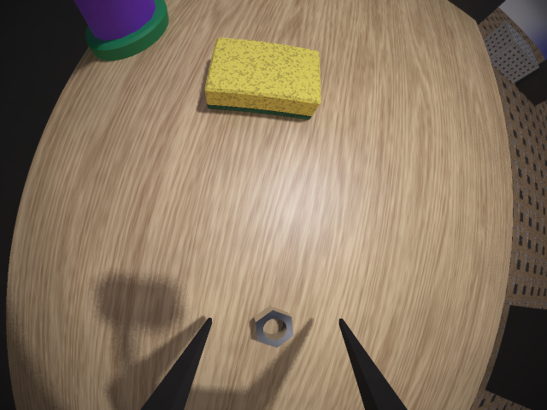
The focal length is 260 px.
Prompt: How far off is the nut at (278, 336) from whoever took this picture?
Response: 17.3cm

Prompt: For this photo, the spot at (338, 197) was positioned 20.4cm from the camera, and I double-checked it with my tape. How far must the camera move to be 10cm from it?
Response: 10.4cm

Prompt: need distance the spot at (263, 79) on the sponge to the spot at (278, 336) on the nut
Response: 19cm

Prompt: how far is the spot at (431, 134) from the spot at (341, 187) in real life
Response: 13cm

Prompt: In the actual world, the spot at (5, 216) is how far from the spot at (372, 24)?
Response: 70cm

